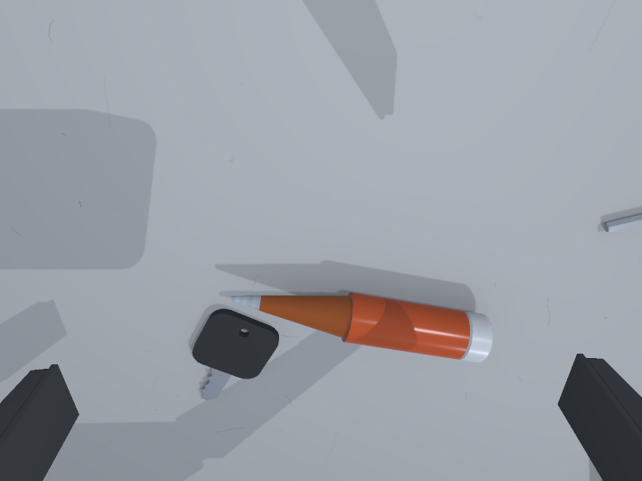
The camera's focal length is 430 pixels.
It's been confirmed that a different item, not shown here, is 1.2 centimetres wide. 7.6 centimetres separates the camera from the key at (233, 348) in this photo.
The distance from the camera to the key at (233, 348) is 7.6 centimetres.
